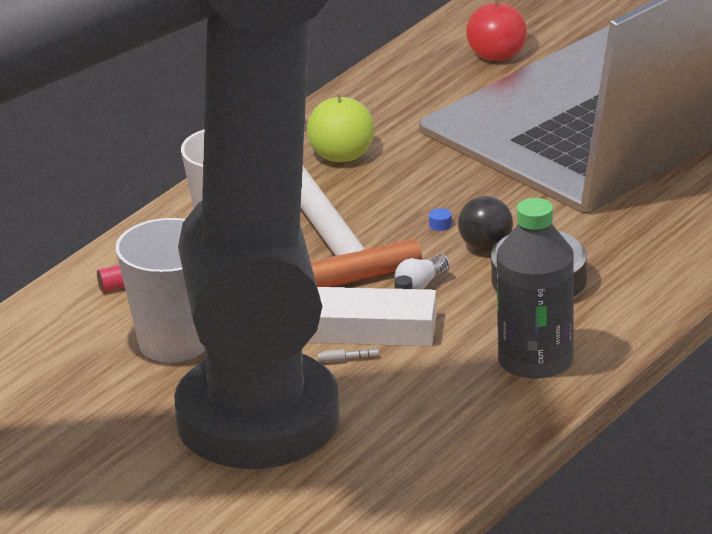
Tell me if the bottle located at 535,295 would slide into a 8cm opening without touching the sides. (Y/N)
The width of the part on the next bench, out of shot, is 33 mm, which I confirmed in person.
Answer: Y.
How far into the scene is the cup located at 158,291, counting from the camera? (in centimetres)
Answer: Roughly 275cm.
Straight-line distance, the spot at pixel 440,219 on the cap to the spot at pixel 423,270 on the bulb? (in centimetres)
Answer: Roughly 11cm.
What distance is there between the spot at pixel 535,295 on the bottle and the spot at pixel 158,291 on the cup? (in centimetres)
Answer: Roughly 32cm.
